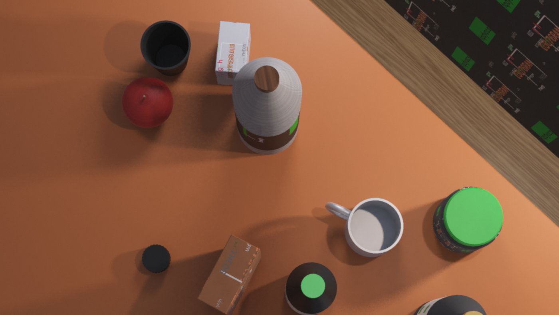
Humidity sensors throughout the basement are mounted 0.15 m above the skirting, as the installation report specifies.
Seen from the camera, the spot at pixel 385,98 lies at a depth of 1.72 m.
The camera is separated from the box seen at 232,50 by 1.64 m.
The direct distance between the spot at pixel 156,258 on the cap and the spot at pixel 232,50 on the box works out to 0.31 m.
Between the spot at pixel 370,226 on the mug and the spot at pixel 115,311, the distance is 0.38 m.
